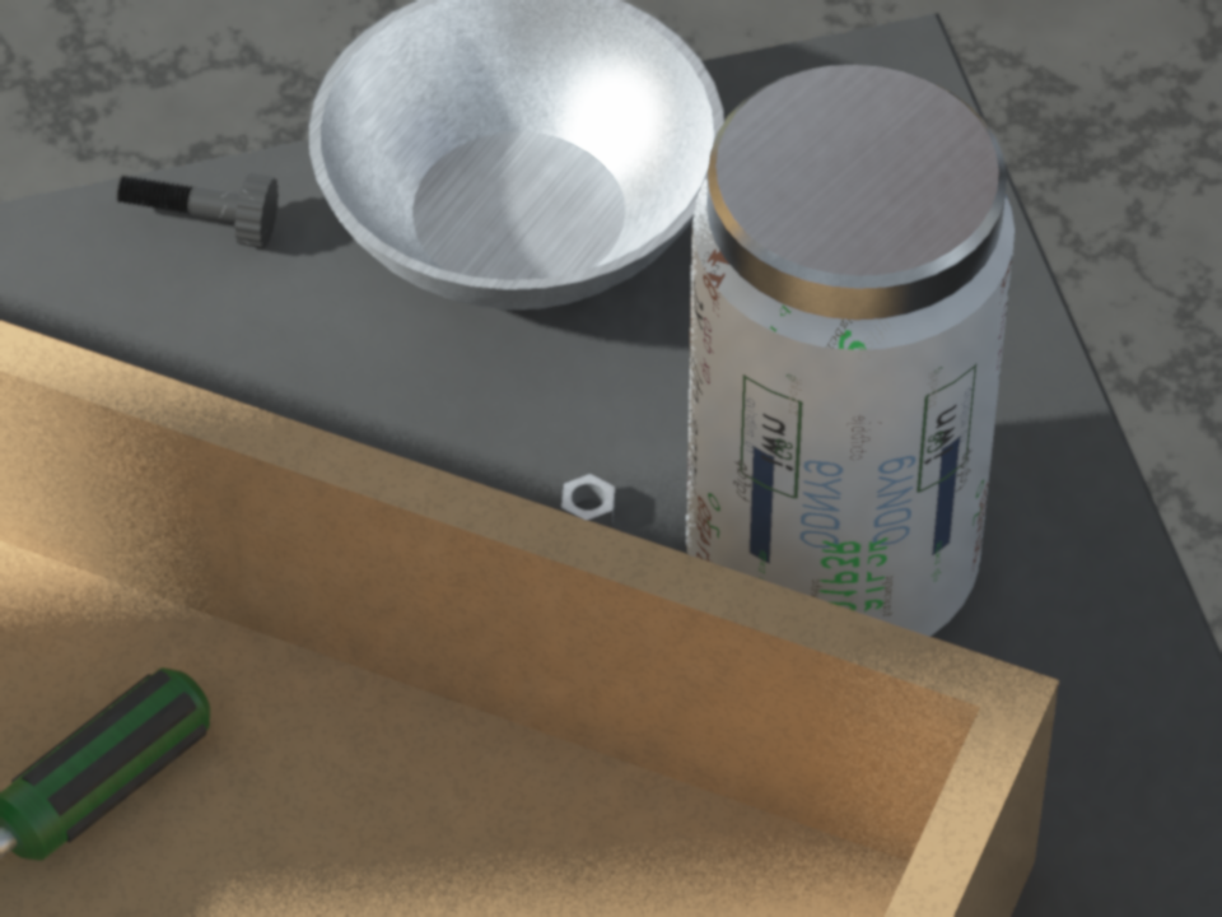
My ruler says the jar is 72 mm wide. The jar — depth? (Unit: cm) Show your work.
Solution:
Physical size = 7.2 cm (given)
Opposite edges: (692, 328), (999, 361)
Size in the image = √((999 − 692)² + (361 − 328)²) = 309 px
Focal length ≈ 4480 px
Distance = focal length × physical size ÷ size in the image = 4480 × 7.2 ÷ 309 = 104.4 cm
